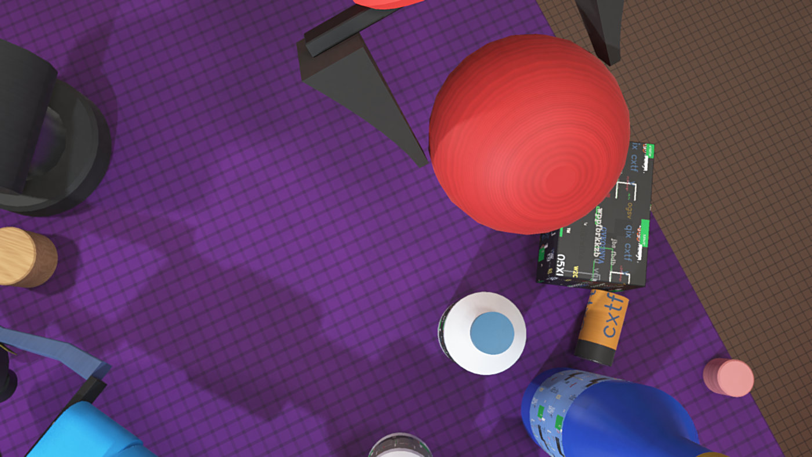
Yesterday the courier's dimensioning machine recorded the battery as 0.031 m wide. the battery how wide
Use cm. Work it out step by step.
True size ≈ 3.1 cm (from the question)
So the width is 3.1 cm.
